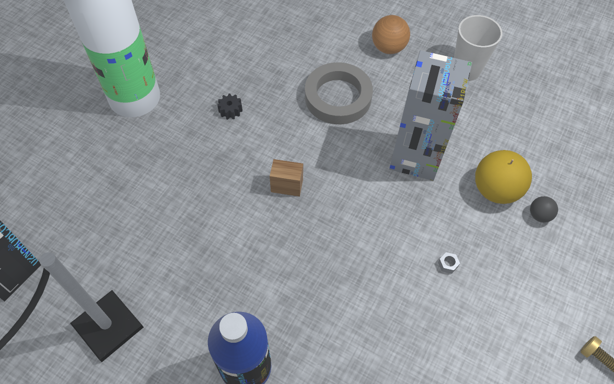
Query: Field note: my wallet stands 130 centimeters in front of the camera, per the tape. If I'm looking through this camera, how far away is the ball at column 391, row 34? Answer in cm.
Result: 105 centimeters
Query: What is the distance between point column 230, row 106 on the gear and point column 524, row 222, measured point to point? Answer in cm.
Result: 50 centimeters
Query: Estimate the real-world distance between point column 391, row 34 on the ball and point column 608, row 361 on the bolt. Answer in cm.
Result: 60 centimeters
